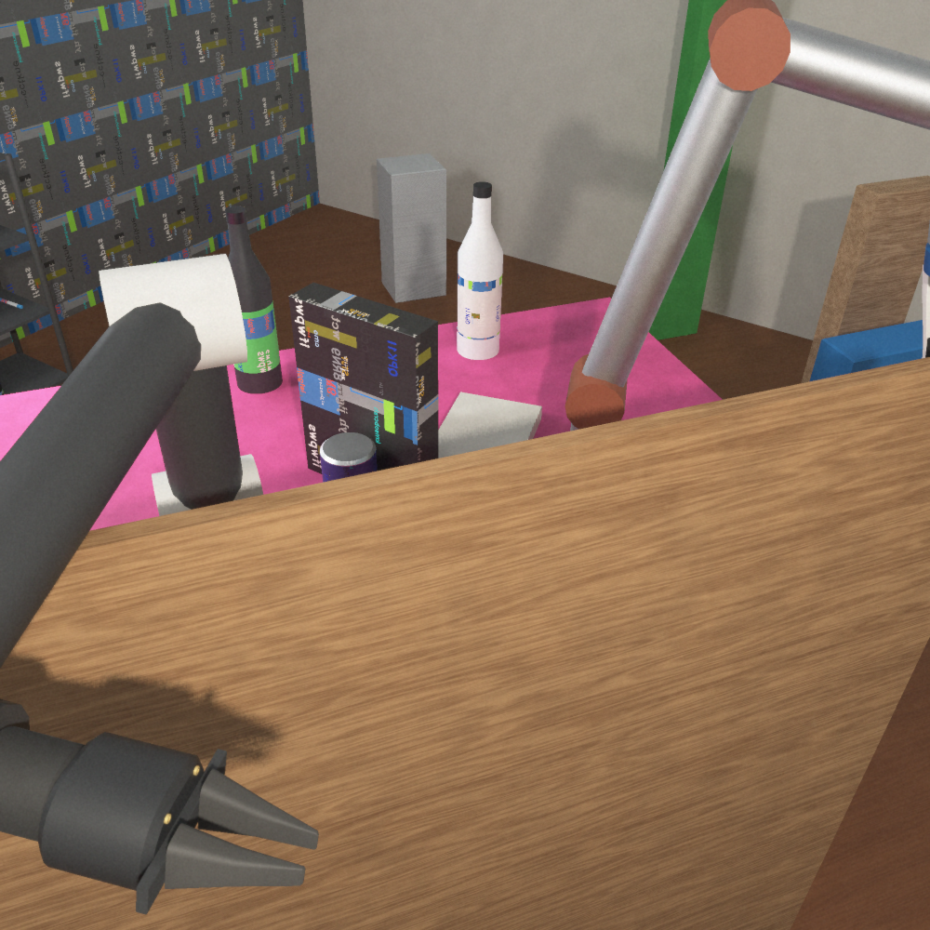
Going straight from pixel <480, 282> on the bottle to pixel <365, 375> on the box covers 421 mm.
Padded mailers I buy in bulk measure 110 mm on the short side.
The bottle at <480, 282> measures 73 mm across.
